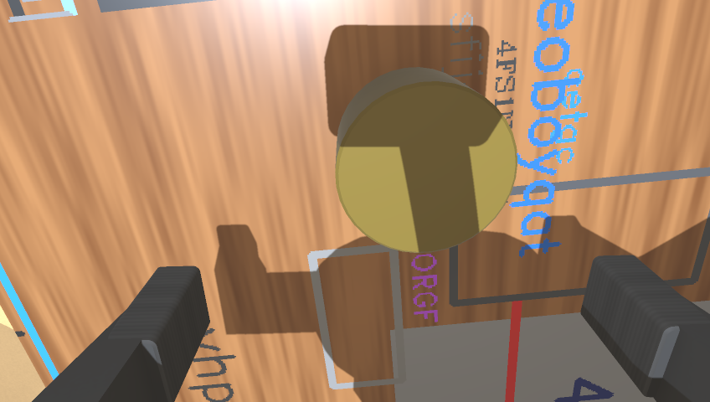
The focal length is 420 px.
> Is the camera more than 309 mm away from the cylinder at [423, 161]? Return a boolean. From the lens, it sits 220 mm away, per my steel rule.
False
